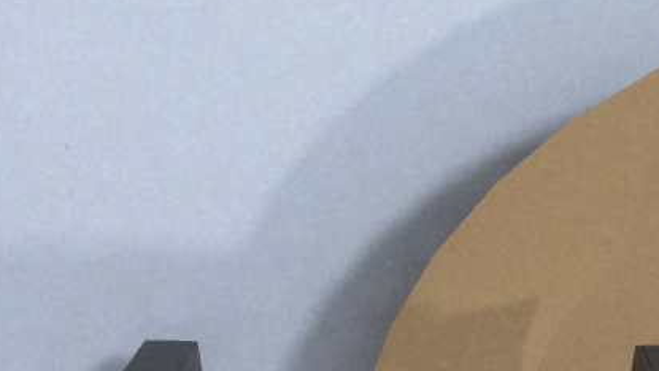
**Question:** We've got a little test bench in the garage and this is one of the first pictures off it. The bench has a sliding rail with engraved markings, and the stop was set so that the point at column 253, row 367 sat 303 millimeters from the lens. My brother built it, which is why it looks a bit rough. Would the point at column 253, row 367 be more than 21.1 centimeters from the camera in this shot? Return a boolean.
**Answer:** true

